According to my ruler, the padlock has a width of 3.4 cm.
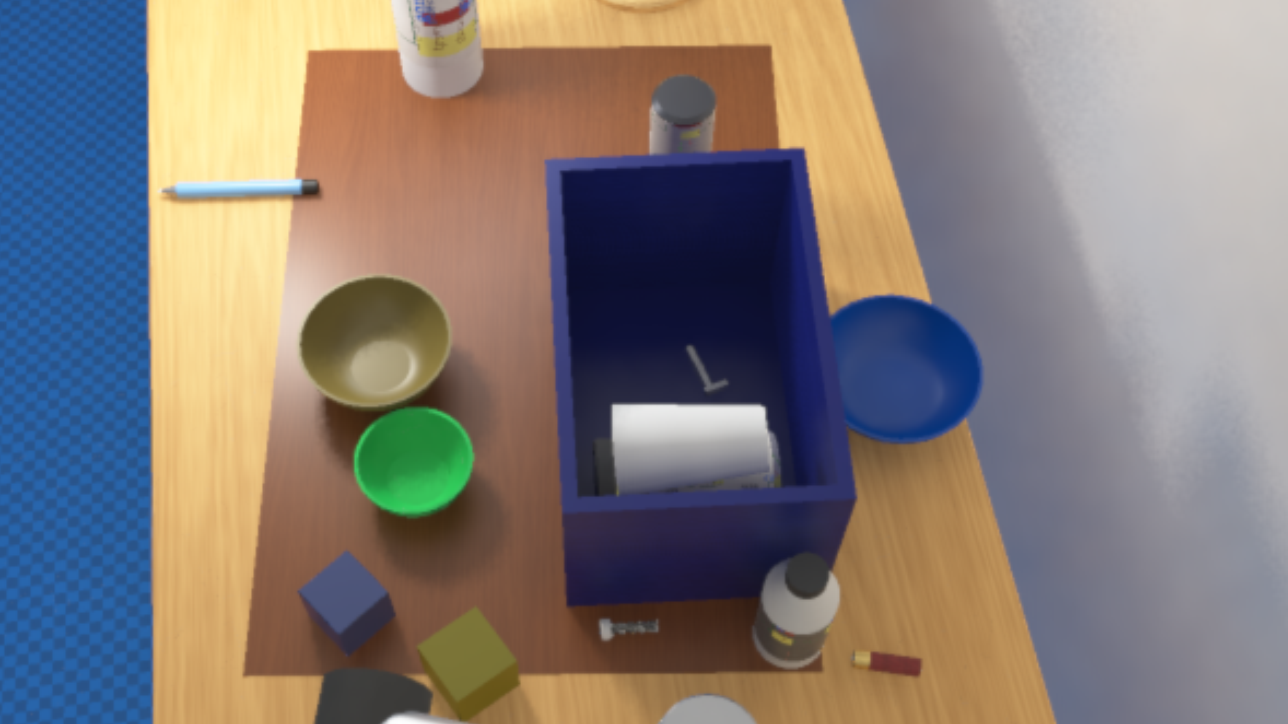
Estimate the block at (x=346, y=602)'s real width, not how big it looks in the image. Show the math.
Distance from the camera: about 112.9 cm
Edges: (319, 627), (375, 578)
Span in the image = sqrt((375 - 319)^2 + (627 - 578)^2) = 74 px
Focal length: about 1520 px
Physical span = distance from the camera * span in the image / focal length = 112.9 * 74 / 1520 = 5.5 cm
